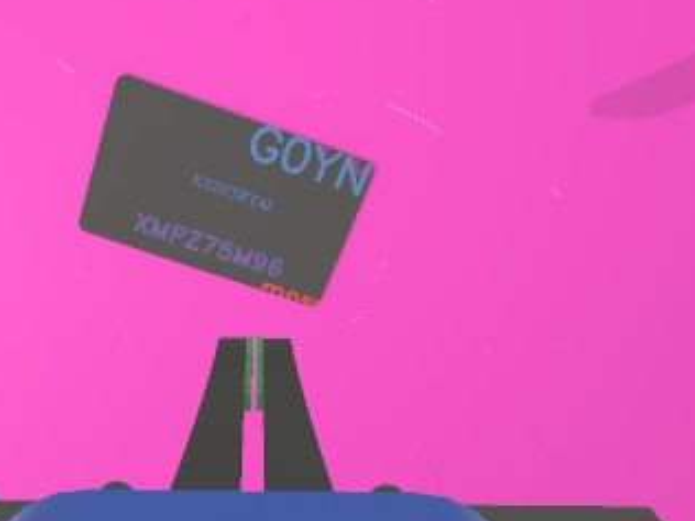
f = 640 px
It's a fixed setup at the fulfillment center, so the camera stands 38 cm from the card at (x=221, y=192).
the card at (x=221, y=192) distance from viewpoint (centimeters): 38
